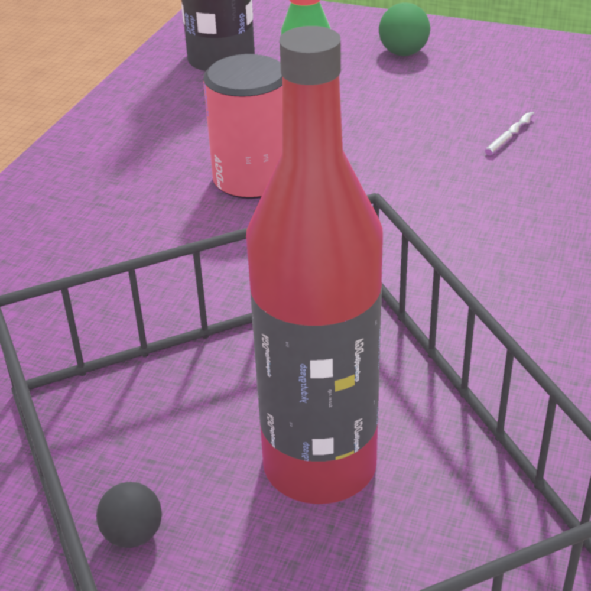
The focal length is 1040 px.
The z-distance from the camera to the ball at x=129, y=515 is 619 mm.
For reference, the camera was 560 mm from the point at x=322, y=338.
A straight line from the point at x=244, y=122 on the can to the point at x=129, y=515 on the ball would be 379 mm long.
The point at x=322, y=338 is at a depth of 560 mm.
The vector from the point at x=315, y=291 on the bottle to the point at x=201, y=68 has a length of 627 mm.
